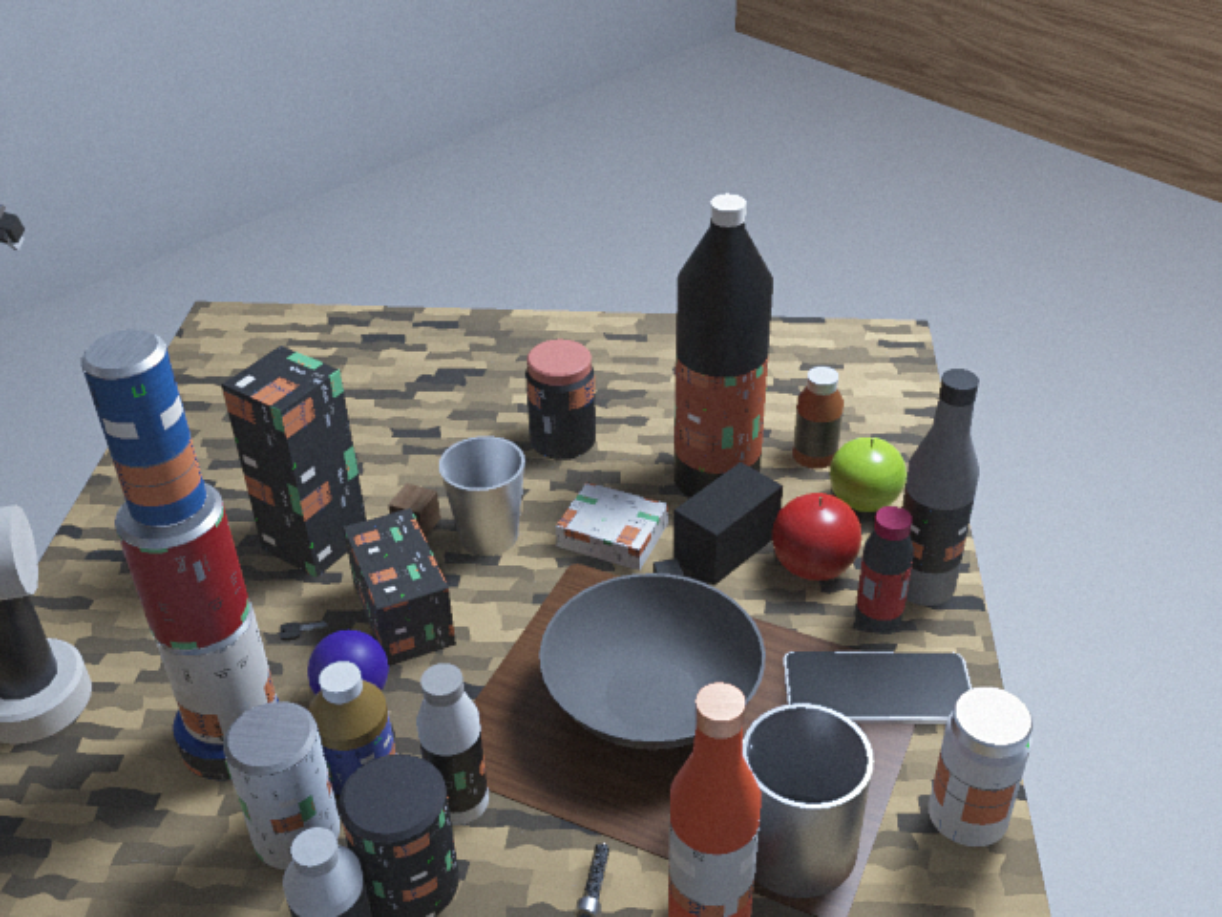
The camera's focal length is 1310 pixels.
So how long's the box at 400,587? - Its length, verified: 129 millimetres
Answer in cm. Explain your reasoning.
Physical size ≈ 12.9 cm, as given
Answer: 12.9 cm
